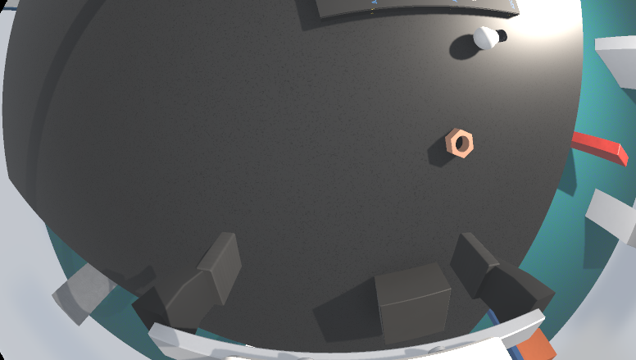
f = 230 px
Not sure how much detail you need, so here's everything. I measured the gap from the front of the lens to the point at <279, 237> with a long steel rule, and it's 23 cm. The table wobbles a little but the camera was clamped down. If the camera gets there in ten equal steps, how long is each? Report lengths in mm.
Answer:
23
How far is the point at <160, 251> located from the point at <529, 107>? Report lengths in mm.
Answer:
490
